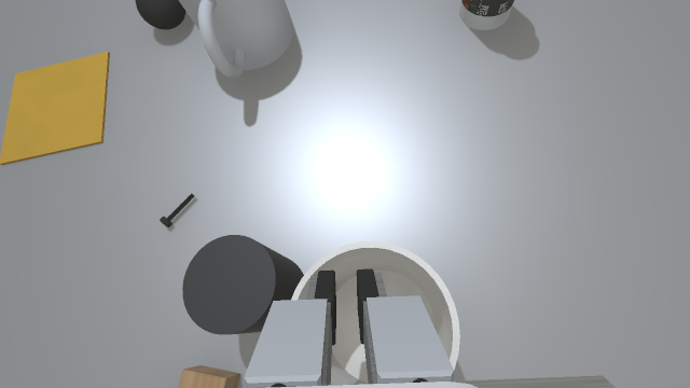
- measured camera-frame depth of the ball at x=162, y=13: 13.2 inches.
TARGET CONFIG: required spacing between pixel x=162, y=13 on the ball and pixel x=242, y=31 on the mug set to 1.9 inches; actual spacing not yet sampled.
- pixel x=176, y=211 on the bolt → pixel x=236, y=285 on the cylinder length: 4.9 inches.
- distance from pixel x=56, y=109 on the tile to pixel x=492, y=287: 16.2 inches.
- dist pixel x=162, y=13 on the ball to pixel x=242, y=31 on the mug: 3.9 inches.
